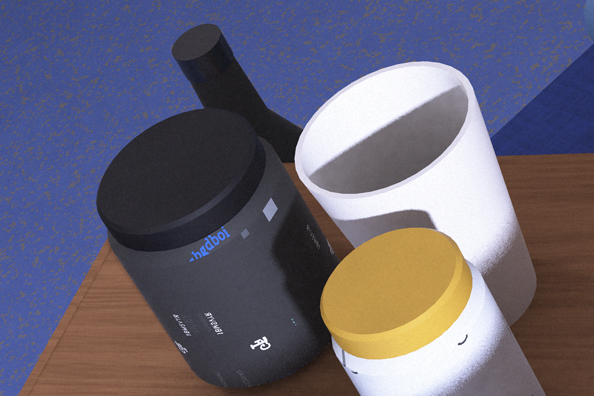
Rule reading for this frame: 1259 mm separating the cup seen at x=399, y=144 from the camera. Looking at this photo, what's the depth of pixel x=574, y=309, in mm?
1239
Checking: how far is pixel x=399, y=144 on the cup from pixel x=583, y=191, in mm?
107
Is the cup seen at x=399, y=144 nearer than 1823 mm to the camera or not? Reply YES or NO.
YES.
